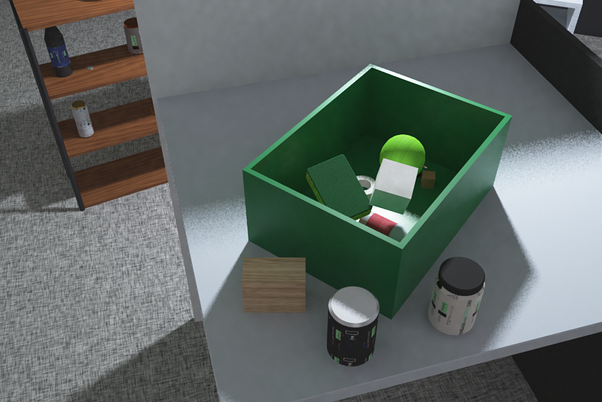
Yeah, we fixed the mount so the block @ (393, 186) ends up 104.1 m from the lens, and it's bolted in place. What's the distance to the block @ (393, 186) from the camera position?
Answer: About 104.1 centimeters, going by the photo. Is 104.1 m a typo?
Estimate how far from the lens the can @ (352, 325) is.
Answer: 91.7 centimeters
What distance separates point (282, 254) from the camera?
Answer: 114 centimeters
